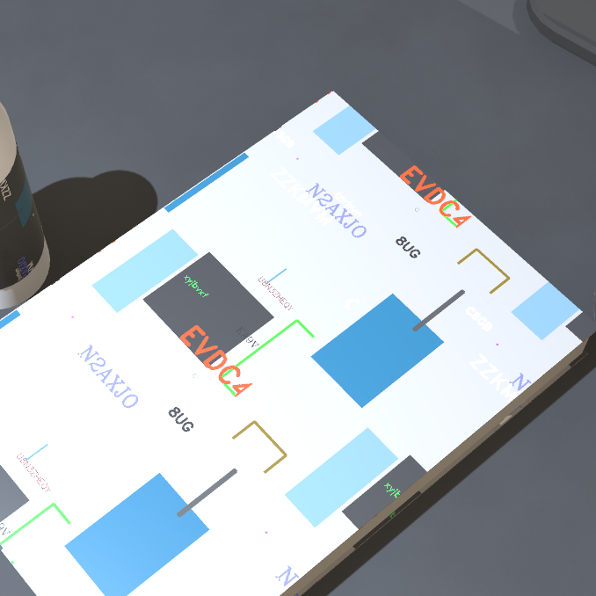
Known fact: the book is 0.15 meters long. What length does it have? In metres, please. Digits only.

0.15

